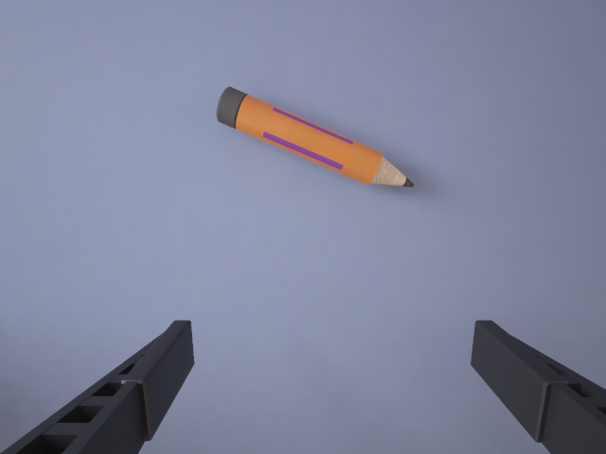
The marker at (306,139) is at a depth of 15.2 cm.
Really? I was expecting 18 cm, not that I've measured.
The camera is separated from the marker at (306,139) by 15.2 cm.
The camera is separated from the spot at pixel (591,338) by 19.1 cm.
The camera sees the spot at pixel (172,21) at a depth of 15.9 cm.
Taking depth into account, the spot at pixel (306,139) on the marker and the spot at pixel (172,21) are 9.6 cm apart.
